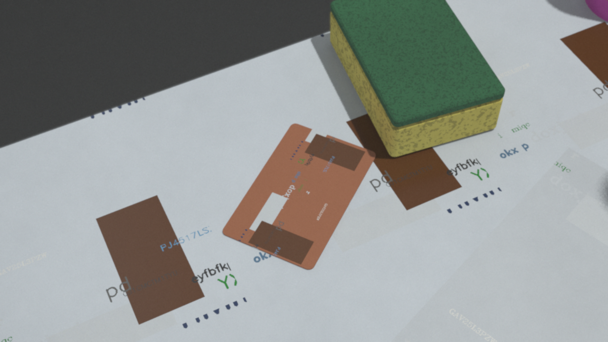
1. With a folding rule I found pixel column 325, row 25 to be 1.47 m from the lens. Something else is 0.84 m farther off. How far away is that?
2.31 m
